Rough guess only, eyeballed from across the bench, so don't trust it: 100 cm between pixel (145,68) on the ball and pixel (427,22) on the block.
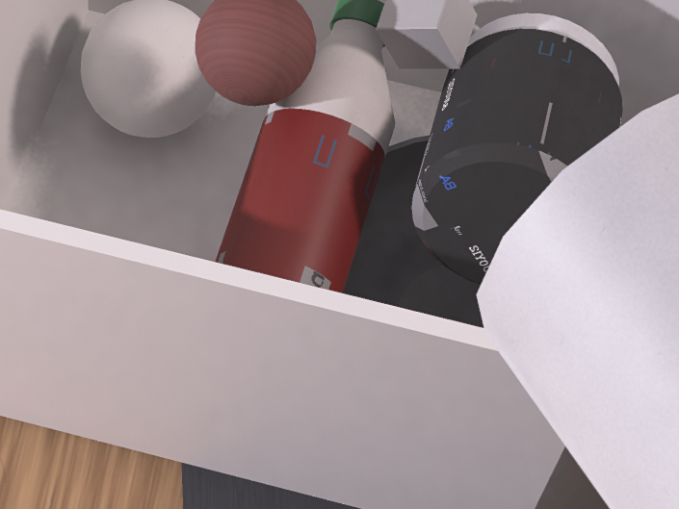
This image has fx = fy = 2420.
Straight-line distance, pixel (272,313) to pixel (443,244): 12 cm.
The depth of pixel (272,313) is 103 cm.
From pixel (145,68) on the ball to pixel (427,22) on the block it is 16 cm.
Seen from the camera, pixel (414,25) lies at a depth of 113 cm.
